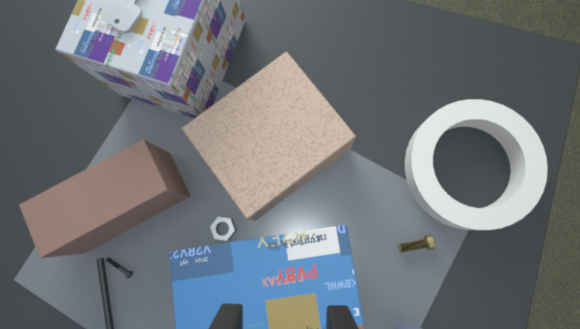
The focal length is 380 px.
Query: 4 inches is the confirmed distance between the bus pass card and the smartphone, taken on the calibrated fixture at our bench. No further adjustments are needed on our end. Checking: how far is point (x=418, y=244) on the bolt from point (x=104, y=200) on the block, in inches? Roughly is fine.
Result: About 10 inches.
